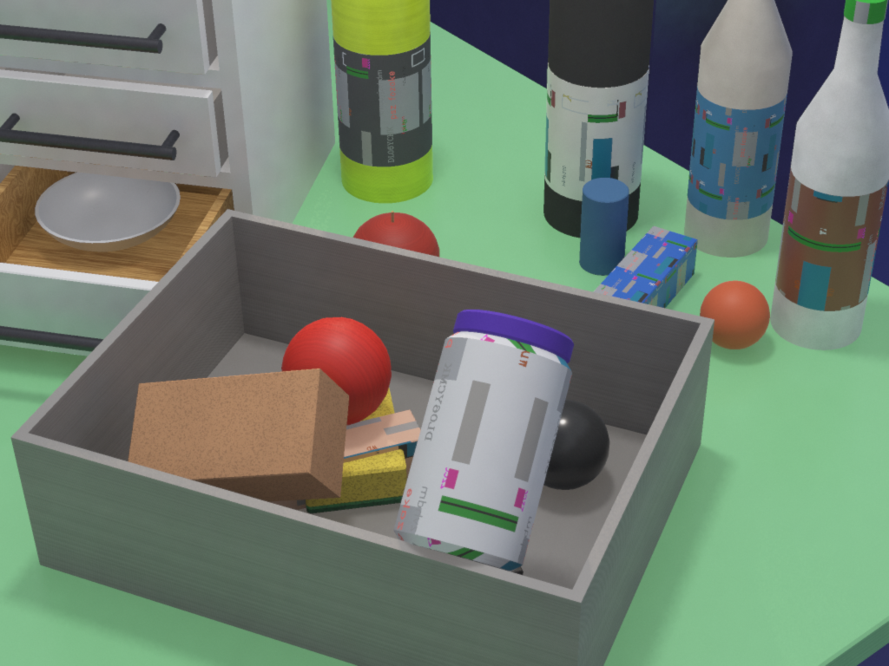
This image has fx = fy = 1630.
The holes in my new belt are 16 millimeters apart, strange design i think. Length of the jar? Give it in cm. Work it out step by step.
Depth ≈ 99.2 cm
Edge pixels: (456, 555), (520, 317)
Apparent size = √((520 − 456)² + (555 − 317)²) = 246 px
True size = depth × apparent size / focal length = 99.2 × 246 / 1630 = 15.0 cm
